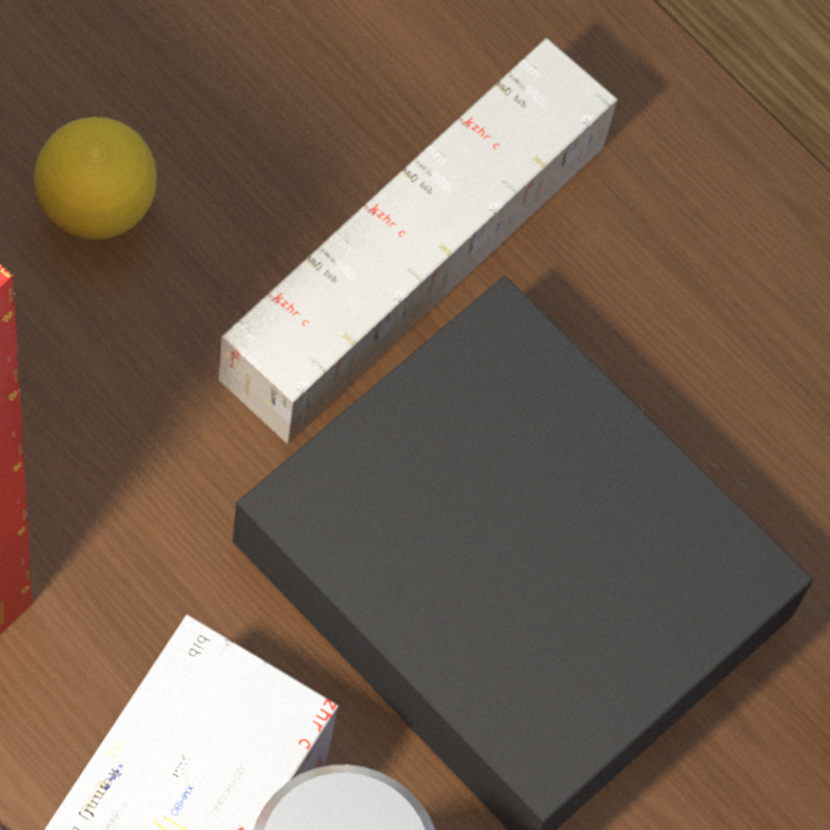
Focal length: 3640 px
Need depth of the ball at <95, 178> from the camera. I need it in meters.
1.42
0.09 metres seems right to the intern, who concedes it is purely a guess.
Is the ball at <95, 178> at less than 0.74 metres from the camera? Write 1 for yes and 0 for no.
0
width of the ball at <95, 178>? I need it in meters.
0.05
